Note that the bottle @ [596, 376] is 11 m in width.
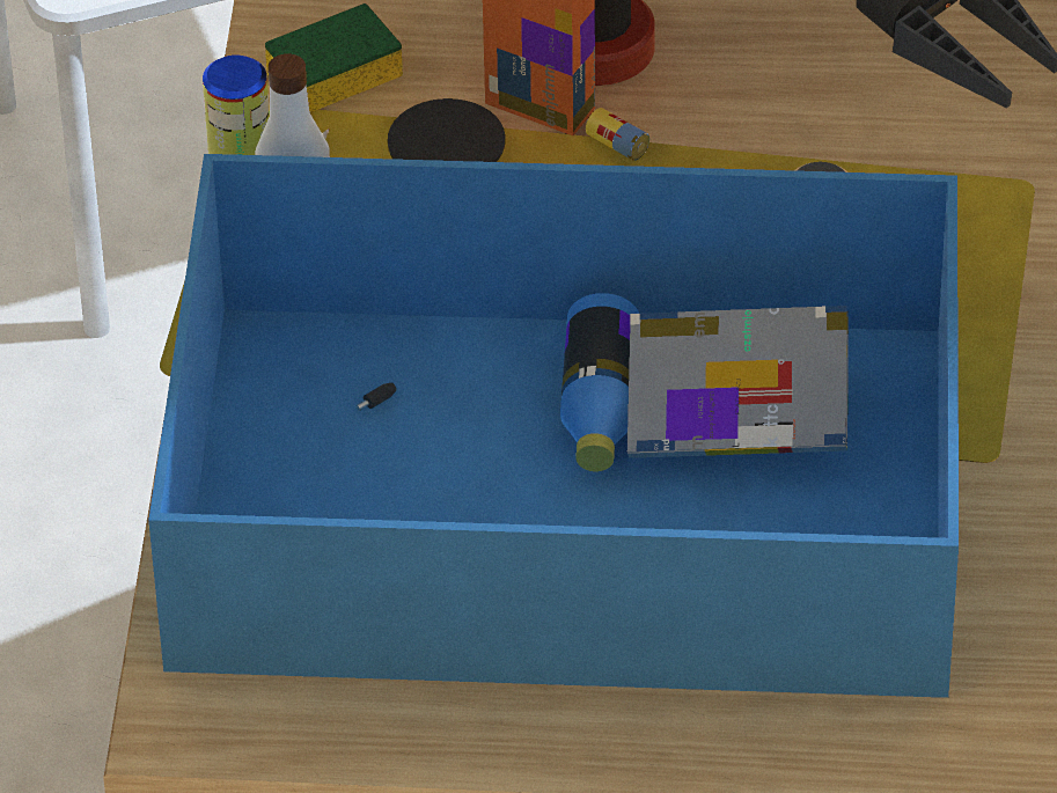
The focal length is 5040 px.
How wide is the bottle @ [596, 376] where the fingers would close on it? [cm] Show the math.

11 m can't be right, so I'll go by the picture.
Distance ≈ 399.6 cm
Edge pixels: (562, 378), (628, 384)
Span in the image = √((628 - 562)² + (384 - 378)²) = 66 px
Real span = distance × span in the image / focal length = 399.6 × 66 / 5040 = 5.2 cm
